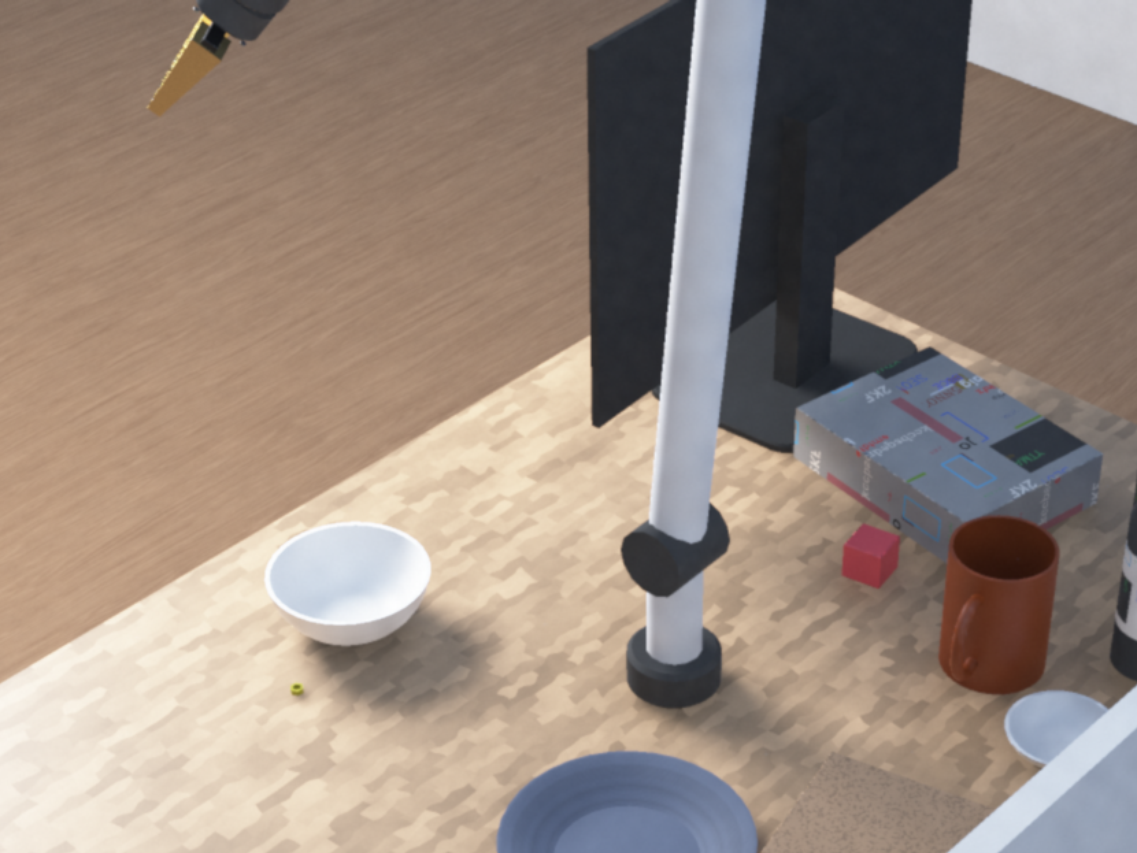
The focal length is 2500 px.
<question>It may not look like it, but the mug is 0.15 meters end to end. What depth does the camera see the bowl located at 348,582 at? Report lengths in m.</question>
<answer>2.21</answer>
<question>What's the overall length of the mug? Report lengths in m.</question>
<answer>0.15</answer>
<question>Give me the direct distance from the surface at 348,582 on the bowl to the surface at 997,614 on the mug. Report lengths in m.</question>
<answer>0.58</answer>
